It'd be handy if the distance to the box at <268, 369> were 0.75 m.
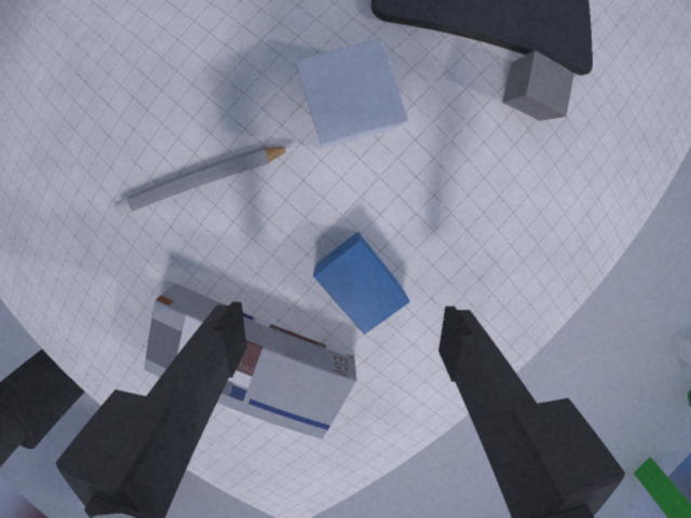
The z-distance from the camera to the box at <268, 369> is 0.19 m.
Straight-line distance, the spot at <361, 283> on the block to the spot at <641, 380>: 2.32 m.
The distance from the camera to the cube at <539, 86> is 0.15 m.
